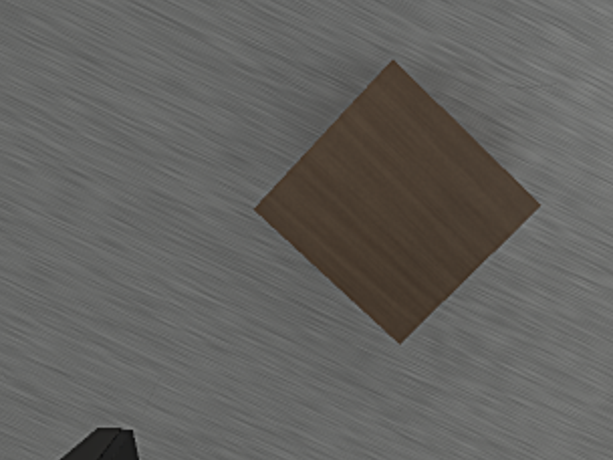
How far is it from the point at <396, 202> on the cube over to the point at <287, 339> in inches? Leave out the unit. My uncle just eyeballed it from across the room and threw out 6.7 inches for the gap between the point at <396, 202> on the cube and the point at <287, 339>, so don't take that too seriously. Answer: 3.2
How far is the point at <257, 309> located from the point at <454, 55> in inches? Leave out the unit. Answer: 4
